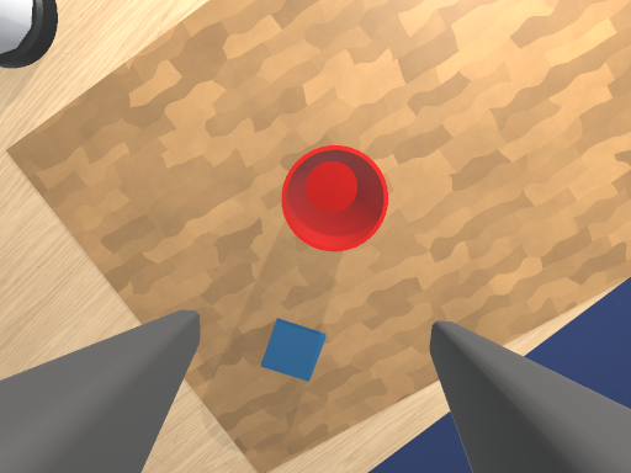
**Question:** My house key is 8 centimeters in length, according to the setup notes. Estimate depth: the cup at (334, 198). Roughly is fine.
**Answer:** around 36 centimeters

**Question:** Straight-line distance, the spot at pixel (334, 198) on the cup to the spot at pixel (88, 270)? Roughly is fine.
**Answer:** around 24 centimeters

